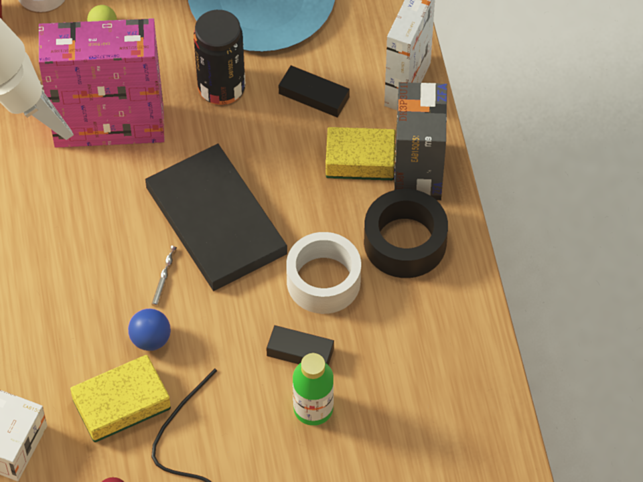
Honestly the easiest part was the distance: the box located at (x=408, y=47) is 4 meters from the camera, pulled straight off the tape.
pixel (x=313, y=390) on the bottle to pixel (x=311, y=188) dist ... 0.49 meters.
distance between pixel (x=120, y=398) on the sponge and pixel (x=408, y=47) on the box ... 0.8 meters.
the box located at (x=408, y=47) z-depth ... 4 meters.
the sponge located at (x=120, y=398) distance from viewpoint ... 3.83 meters.
